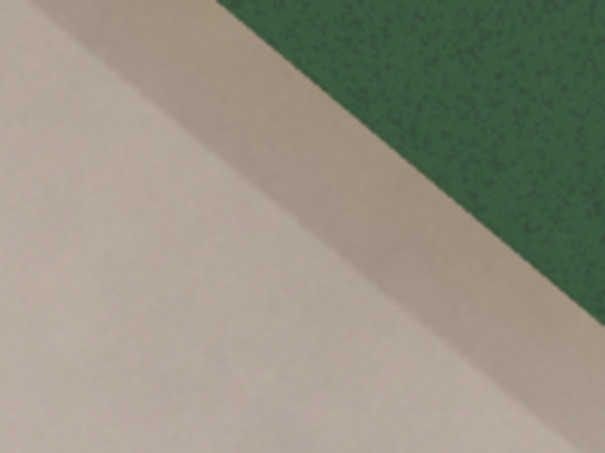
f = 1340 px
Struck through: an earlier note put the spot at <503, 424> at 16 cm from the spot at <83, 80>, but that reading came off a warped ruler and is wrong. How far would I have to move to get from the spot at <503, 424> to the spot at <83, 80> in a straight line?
7.5 cm

